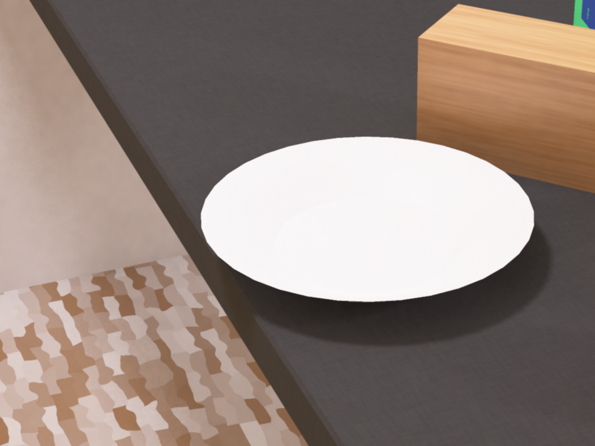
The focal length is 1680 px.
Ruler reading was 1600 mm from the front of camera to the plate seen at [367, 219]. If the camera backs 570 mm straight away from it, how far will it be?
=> 2170 mm
